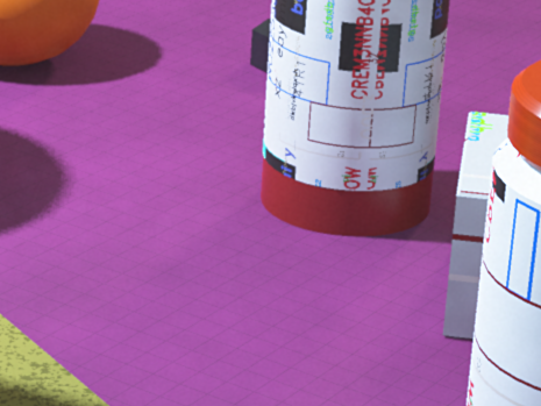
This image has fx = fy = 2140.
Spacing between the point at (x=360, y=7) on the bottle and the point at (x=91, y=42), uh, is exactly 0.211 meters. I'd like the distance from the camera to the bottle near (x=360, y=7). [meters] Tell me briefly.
0.654 meters from the camera.

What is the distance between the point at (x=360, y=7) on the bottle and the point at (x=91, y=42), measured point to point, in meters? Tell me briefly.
0.211 meters

